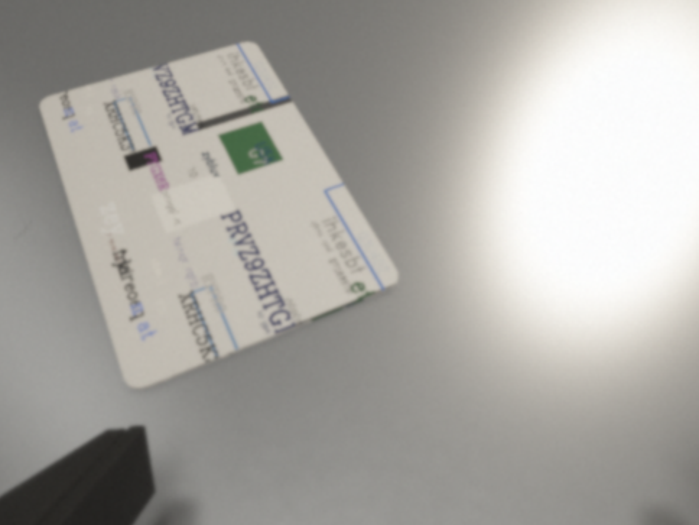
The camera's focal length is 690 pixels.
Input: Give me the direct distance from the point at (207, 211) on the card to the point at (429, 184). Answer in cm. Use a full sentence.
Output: From the point at (207, 211) on the card to the point at (429, 184) it is 4.8 centimeters.
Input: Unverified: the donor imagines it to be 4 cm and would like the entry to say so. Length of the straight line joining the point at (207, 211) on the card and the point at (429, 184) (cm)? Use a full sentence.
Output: The direct distance between the point at (207, 211) on the card and the point at (429, 184) works out to 4.8 centimeters.
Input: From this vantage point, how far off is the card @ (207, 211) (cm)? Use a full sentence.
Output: The distance from the camera to the card @ (207, 211) is 14.8 centimeters.
